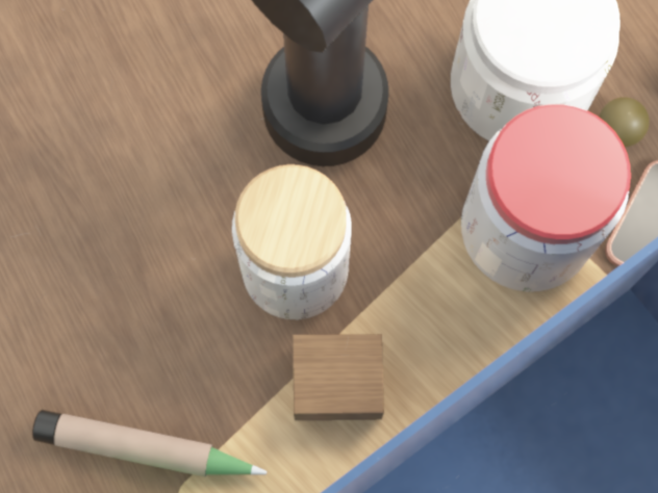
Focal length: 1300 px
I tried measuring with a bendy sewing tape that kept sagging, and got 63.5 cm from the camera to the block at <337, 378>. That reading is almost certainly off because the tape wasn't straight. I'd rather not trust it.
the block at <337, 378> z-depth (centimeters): 72.8
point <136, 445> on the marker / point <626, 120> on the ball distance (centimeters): 34.2
